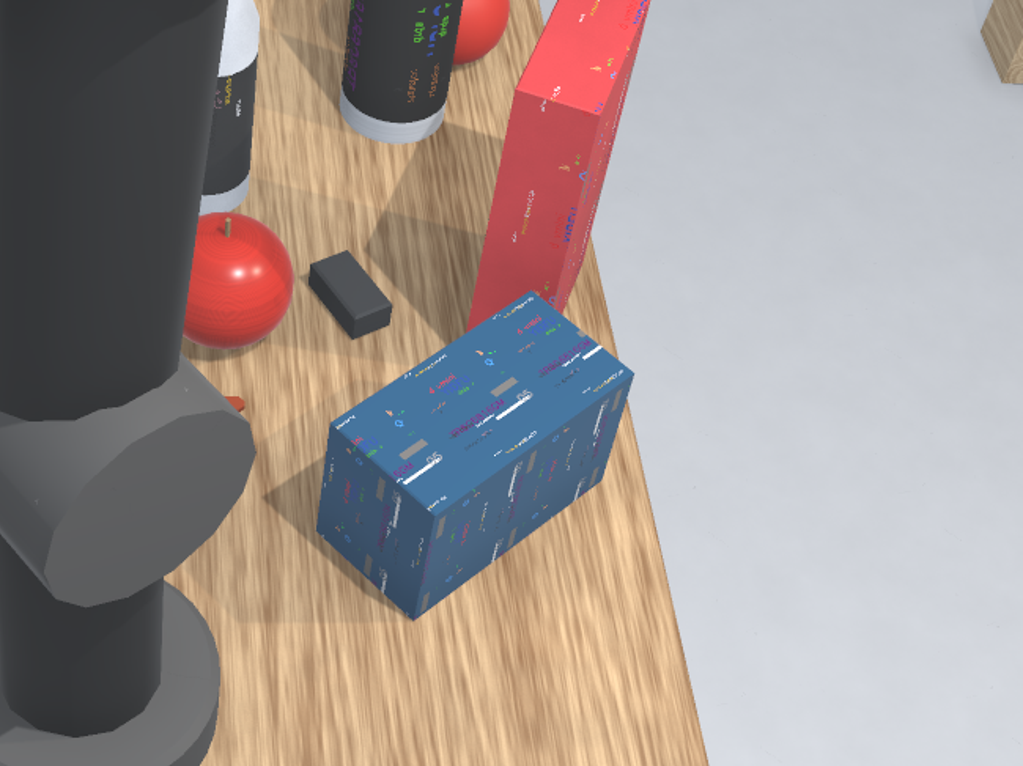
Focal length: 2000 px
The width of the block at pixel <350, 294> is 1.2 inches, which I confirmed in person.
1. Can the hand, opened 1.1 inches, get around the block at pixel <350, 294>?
Nope
